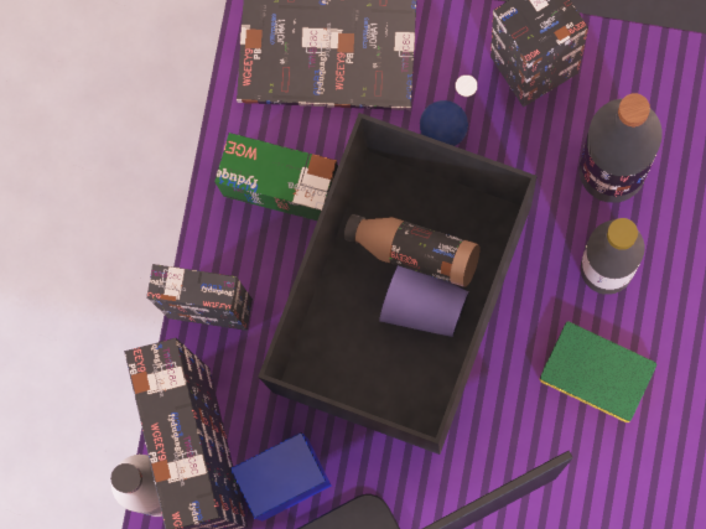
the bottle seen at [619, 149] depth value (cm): 212
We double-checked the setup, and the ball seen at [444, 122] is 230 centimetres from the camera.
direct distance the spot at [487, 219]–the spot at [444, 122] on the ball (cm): 12
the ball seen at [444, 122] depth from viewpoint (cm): 230
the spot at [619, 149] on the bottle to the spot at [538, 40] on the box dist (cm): 15
